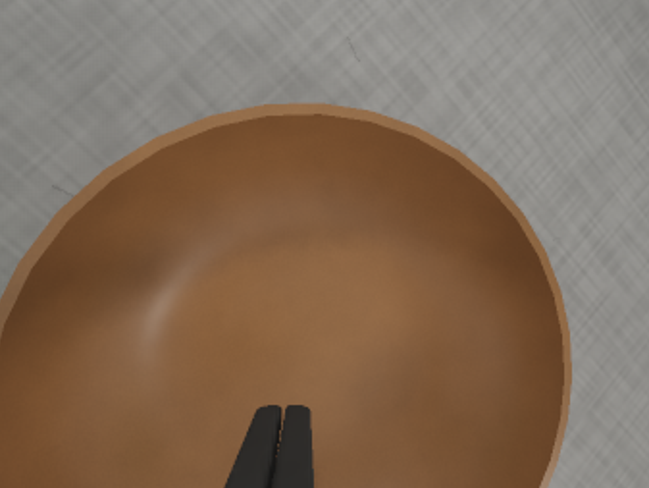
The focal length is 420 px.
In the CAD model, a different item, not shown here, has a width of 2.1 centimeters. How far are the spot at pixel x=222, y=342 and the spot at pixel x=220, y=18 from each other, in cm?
That's roughly 11.5 centimeters.
